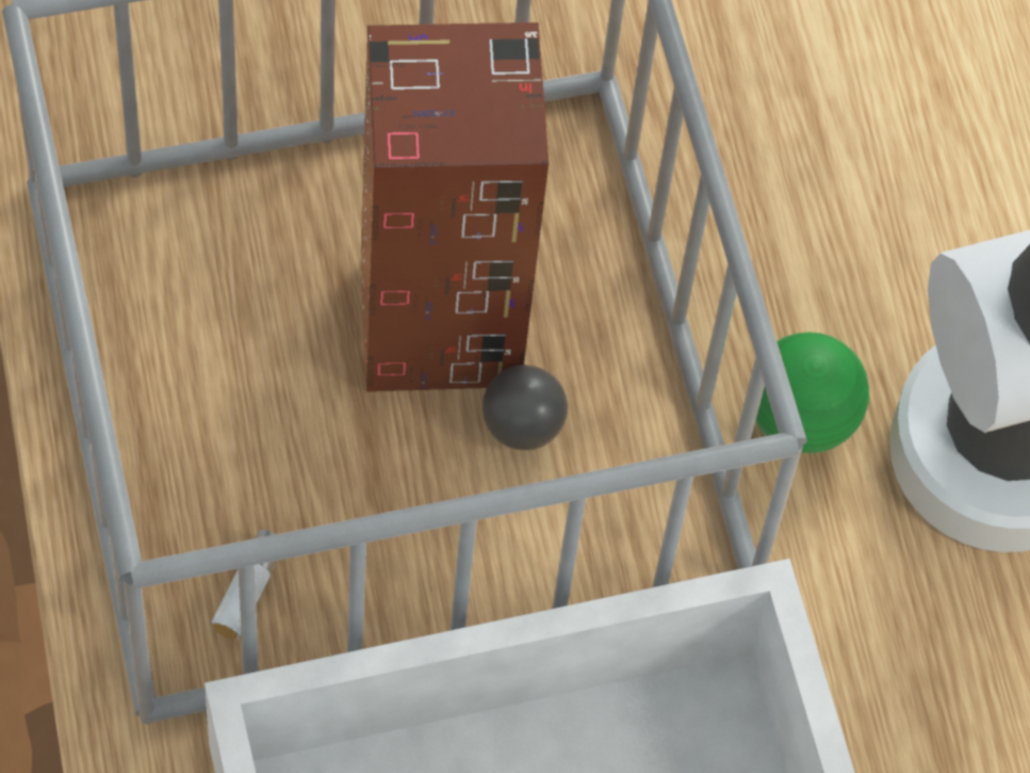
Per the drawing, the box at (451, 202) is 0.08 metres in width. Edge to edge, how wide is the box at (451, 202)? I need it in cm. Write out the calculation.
Real size: about 8.0 cm (as stated)
Answer: 8.0 cm
